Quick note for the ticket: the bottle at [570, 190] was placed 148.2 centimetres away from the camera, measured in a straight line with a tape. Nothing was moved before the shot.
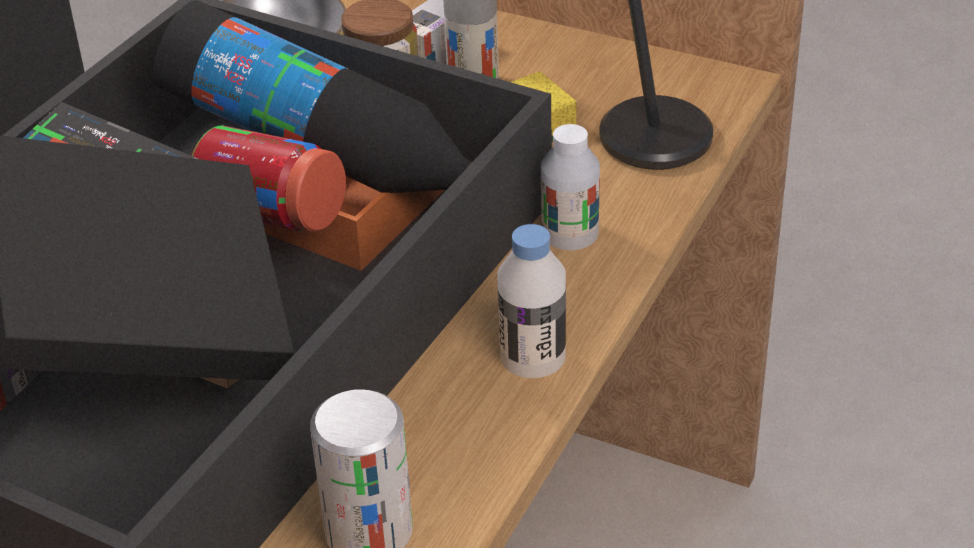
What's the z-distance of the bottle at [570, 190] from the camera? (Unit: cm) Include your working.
Depth ~ 148.2 cm (your figure)
Answer: 148.2 cm
